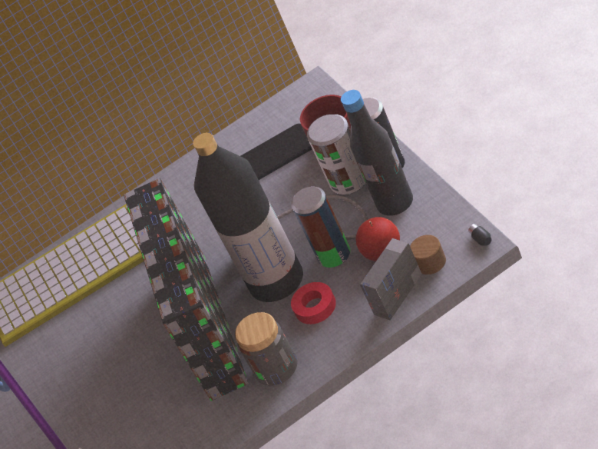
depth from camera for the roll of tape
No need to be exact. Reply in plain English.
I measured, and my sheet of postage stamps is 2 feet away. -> Close to 8 feet.
